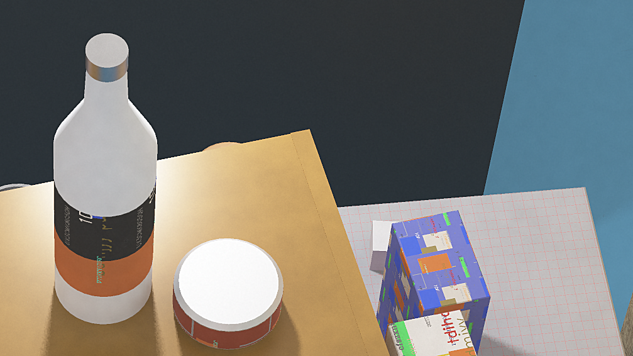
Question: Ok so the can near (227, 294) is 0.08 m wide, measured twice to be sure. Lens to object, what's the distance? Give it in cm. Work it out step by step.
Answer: Real size: about 8.0 cm (given)
Edge pixels: (172, 288), (281, 299)
Size in pixels = sqrt((281 - 172)^2 + (299 - 288)^2) = 110 px
Focal length: about 2830 px
Distance = focal length * real size / size in pixels = 2830 * 8.0 / 110 = 205.8 cm
